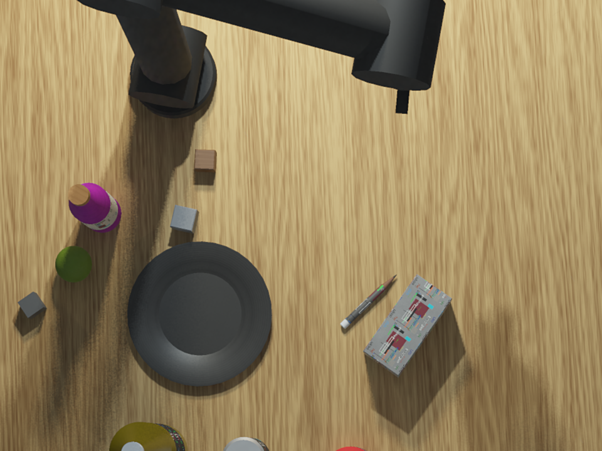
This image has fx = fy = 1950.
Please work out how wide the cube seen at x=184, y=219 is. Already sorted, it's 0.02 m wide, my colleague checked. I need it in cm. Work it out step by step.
Physical size ≈ 2.0 cm (given)
So the width is 2.0 cm.
